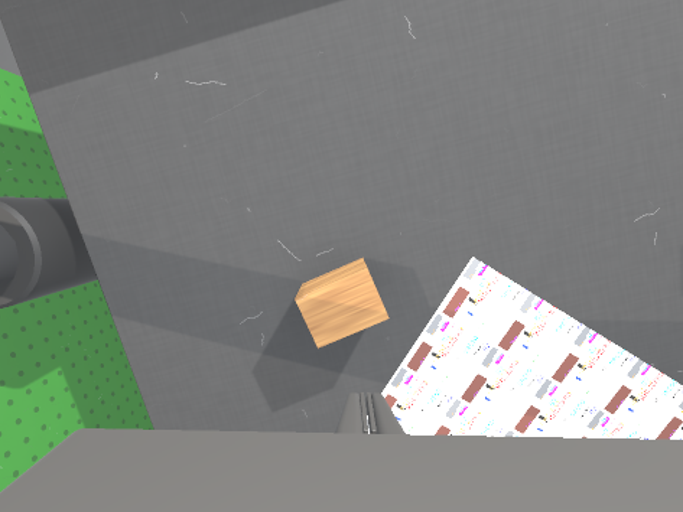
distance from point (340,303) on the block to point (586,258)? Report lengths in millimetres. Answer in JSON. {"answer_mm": 211}
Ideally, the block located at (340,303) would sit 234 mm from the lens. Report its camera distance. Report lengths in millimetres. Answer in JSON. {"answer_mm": 251}
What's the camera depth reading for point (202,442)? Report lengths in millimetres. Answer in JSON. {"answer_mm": 74}
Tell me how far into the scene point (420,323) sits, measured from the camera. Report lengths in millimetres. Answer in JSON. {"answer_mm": 305}
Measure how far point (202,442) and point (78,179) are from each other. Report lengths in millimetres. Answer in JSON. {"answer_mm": 299}
